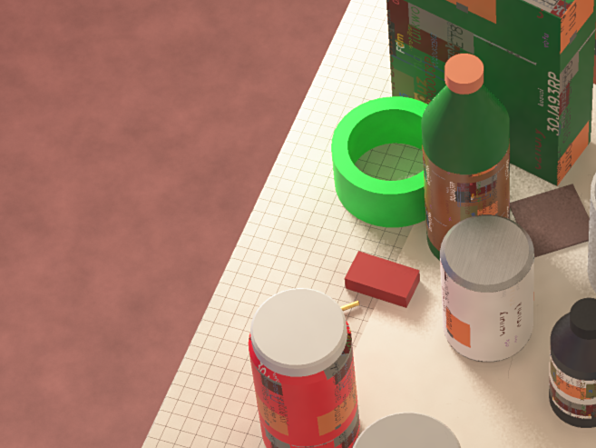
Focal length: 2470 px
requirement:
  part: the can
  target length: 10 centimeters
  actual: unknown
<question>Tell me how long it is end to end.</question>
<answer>13 centimeters</answer>
